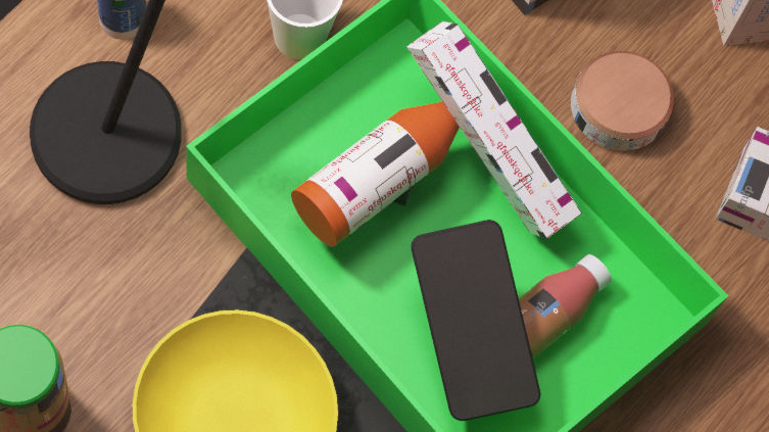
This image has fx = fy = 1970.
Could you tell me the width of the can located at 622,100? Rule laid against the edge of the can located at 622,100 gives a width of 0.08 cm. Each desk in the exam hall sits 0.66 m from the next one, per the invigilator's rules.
I think there's been a mix-up: it looks like 0.08 m, not 0.08 cm.
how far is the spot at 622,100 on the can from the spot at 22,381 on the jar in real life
Around 0.59 m
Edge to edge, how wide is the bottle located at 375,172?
Around 0.06 m
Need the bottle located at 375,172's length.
Around 0.16 m
